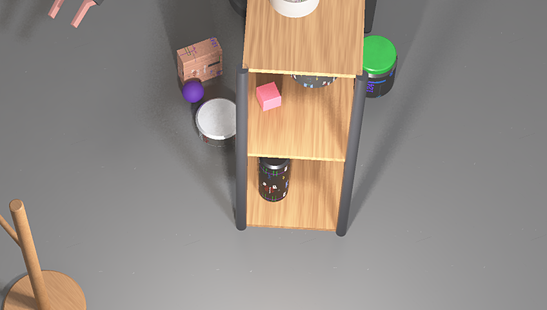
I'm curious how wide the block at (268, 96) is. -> 0.04m
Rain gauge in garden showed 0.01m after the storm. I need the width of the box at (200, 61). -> 0.08m
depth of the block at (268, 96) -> 2.6m
